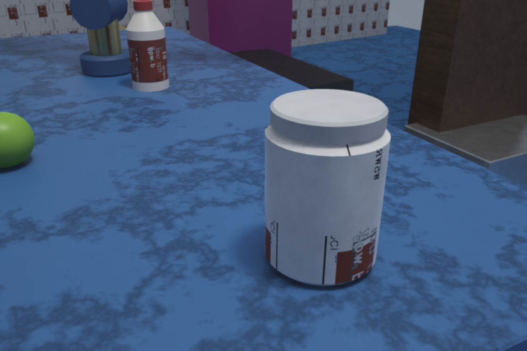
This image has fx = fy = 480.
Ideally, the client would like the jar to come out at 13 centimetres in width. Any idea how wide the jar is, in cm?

8.2

